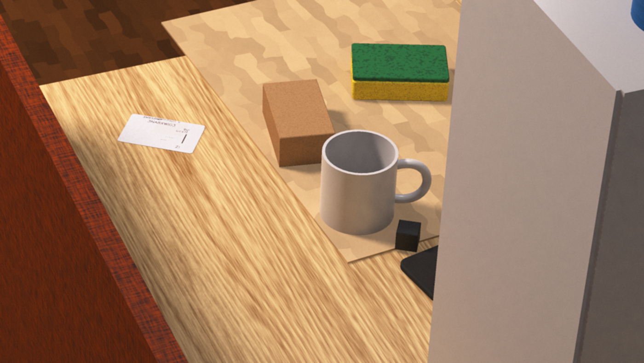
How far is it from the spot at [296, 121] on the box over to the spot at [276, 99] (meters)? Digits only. 0.05
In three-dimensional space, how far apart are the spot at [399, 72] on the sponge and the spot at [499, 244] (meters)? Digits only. 0.64
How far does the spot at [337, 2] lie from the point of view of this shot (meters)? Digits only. 2.23
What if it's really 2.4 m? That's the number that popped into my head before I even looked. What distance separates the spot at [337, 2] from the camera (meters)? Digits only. 2.23
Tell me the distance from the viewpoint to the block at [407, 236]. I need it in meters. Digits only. 1.84
